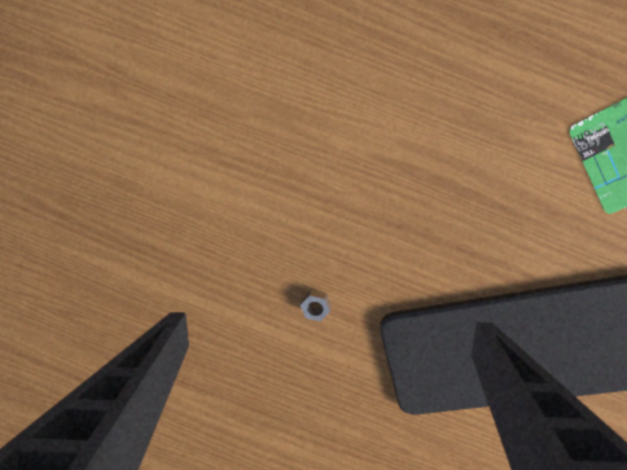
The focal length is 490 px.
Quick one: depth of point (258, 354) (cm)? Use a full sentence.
The distance between the lens and point (258, 354) is 32.6 centimetres.
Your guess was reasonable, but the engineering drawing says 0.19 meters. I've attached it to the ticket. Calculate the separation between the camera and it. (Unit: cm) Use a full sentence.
The distance from the camera to point (258, 354) is 19 centimetres.
